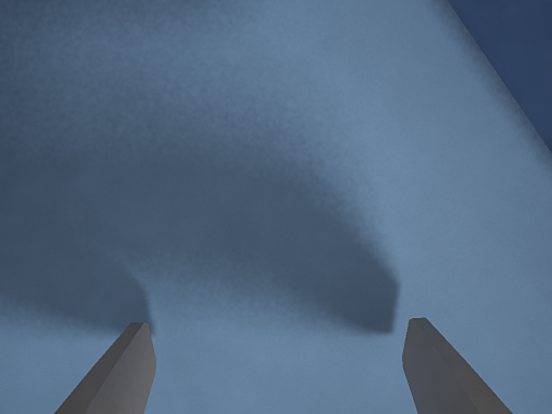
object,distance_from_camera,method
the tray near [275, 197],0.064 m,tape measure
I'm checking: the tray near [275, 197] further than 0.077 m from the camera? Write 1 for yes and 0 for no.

0

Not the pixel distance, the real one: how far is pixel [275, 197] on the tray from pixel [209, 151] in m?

Straight line: 0.015 m.

